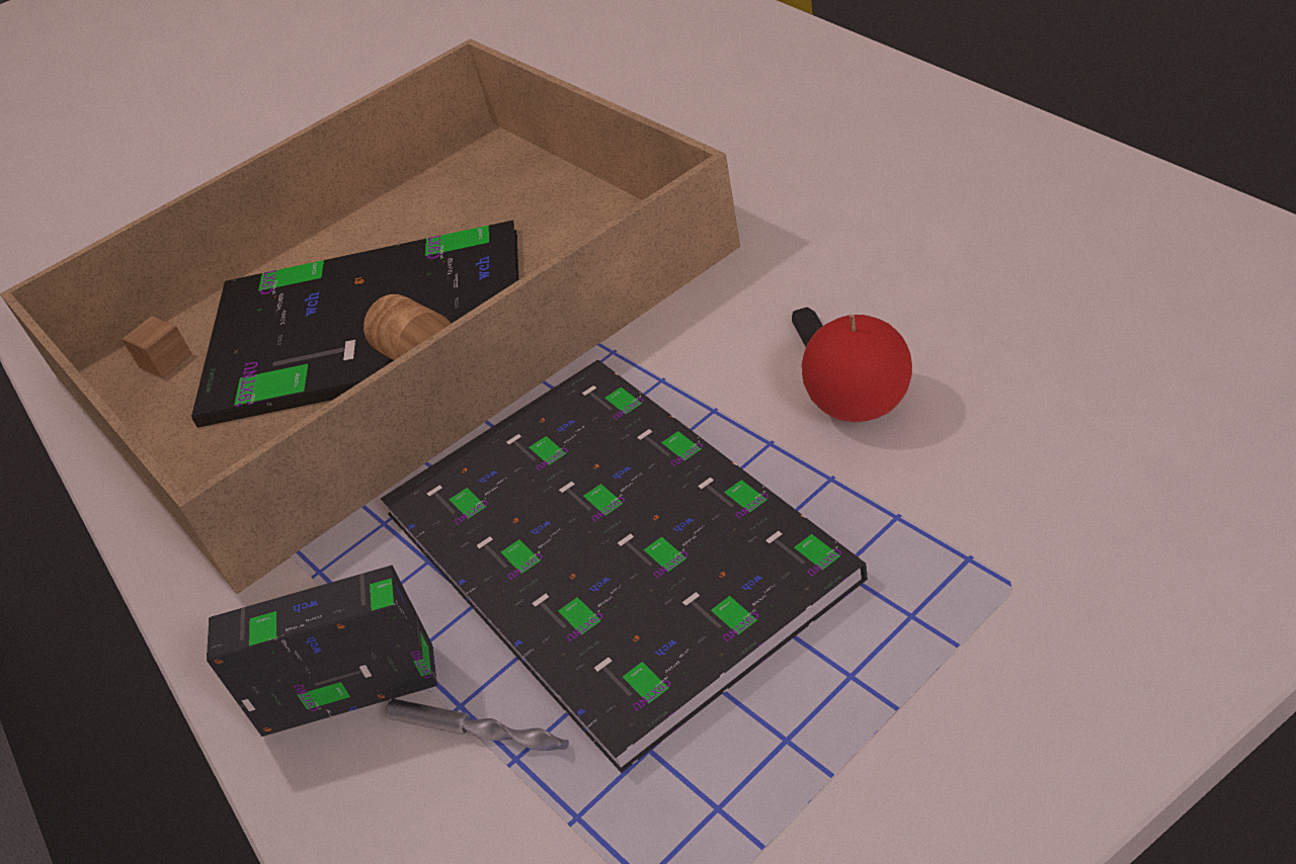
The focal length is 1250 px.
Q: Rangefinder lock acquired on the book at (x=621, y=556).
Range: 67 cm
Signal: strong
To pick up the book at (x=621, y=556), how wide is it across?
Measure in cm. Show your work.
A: Distance from the camera = 67.0 cm (given)
Opposite edges: (505, 645), (720, 452)
Size in the image = sqrt((720 - 505)^2 + (645 - 452)^2) = 289 px
Physical size = distance from the camera * size in the image / focal length = 67.0 * 289 / 1250 = 15.5 cm
